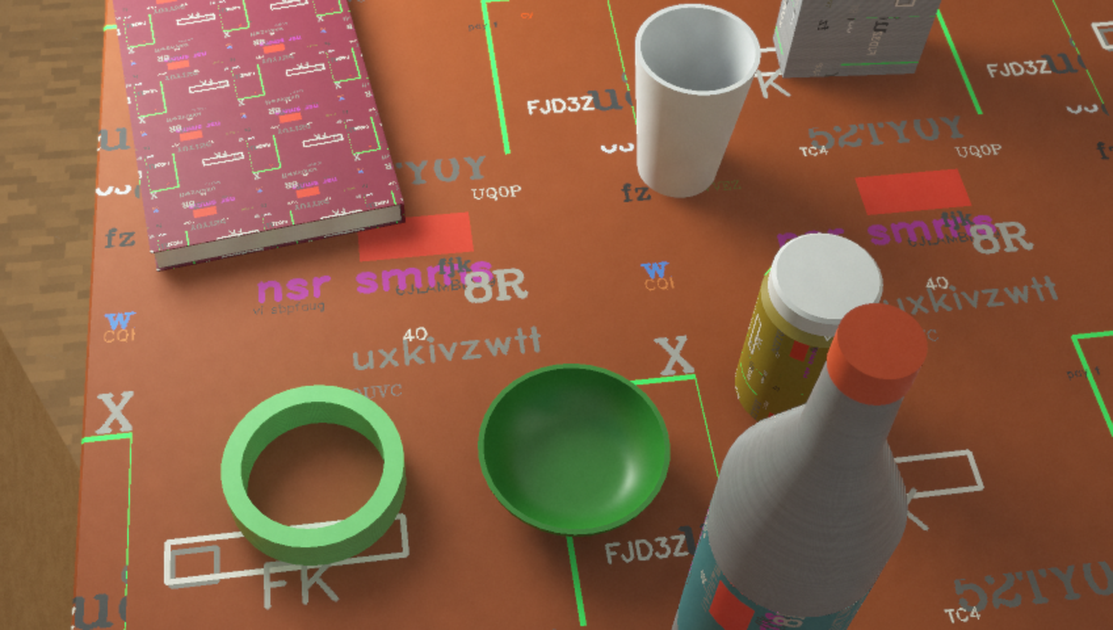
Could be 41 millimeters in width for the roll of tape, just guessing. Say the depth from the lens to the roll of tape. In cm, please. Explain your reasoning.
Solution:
True span ≈ 9.5 cm
Edge pixels: (226, 497), (403, 453)
Apparent span = √((403 − 226)² + (497 − 453)²) = 182 px
Focal length ≈ 1350 px
Distance from the camera = focal length × true span ÷ apparent span = 1350 × 9.5 ÷ 182 = 70.5 cm
